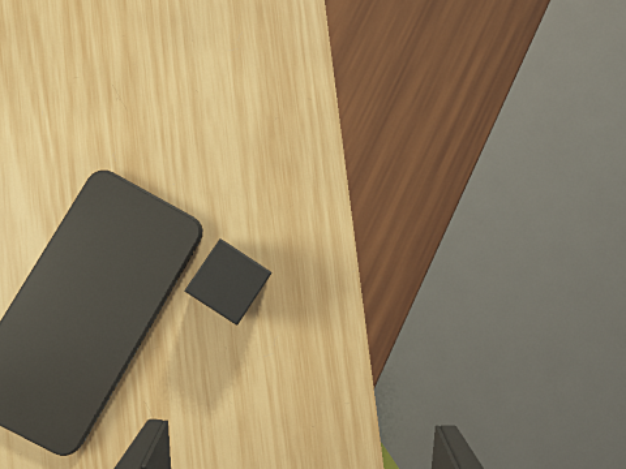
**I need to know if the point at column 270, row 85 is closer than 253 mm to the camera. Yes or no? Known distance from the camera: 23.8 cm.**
Yes

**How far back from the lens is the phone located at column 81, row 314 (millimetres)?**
212 mm

